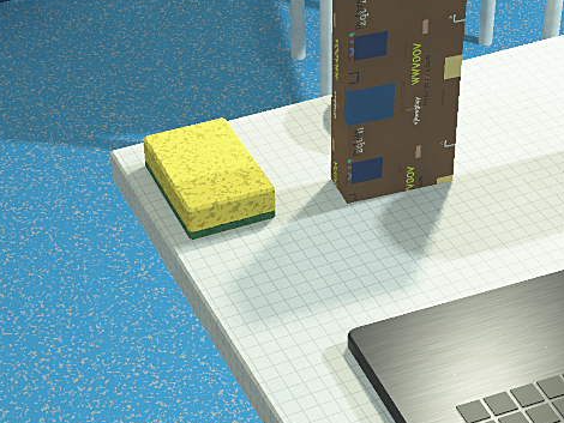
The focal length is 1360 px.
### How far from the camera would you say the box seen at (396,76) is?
Around 97.5 cm.

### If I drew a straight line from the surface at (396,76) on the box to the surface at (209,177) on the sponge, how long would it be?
Around 15.9 cm.

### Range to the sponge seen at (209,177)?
Around 101.2 cm.

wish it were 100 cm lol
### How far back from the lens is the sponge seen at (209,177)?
Around 101.2 cm.

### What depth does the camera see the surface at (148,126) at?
Around 250.3 cm.

